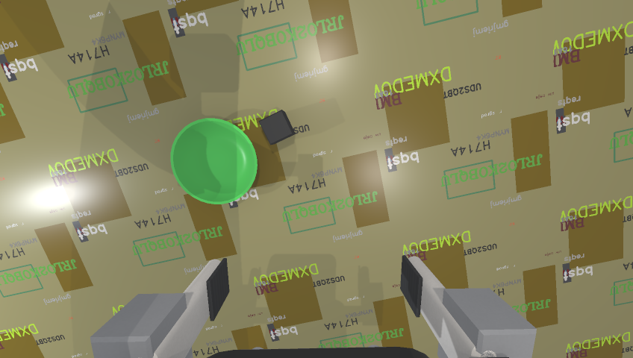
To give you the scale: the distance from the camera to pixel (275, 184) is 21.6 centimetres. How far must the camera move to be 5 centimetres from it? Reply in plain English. It works out to 16.6 centimetres.
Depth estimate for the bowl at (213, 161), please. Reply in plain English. That's 20.9 centimetres.
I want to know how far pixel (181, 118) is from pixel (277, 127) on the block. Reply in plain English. I get 8.9 centimetres.
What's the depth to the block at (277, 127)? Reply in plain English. The depth is 18.6 centimetres.
